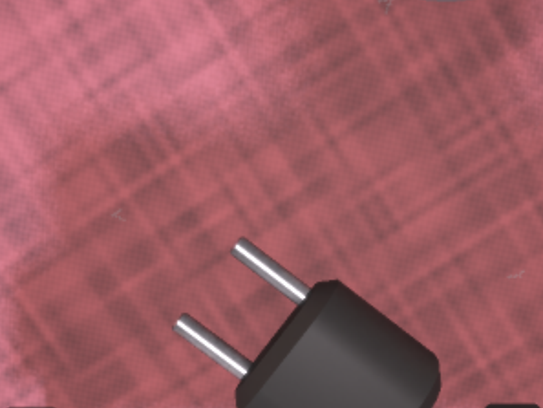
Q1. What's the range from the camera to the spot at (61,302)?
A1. about 14.5 cm

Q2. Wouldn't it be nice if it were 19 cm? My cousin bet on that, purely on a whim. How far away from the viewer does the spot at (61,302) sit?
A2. about 14.5 cm

